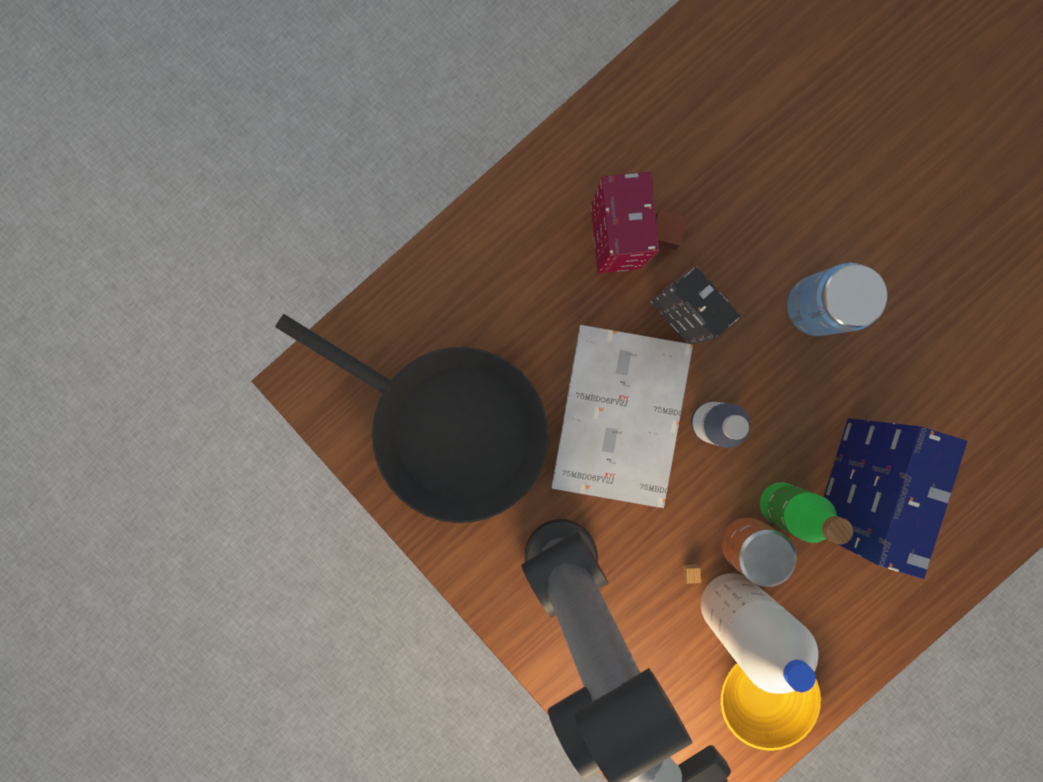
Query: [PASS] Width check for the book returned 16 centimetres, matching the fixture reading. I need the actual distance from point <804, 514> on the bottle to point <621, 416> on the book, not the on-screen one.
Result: 28 centimetres.
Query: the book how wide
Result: 16 centimetres.
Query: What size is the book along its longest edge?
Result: 23.3 centimetres.
